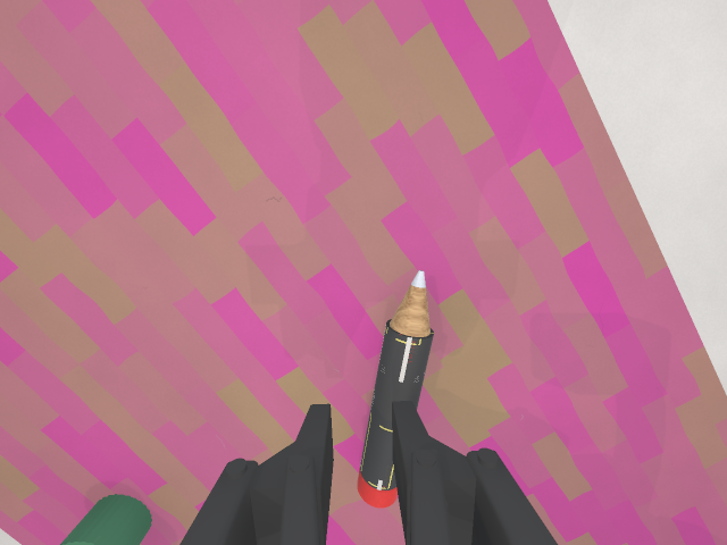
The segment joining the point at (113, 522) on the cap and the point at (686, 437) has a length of 26.3 centimeters.
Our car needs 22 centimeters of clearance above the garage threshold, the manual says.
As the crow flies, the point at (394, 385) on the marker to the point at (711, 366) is 14.2 centimeters.
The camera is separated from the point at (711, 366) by 12.6 centimeters.
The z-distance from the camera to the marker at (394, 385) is 10.6 centimeters.
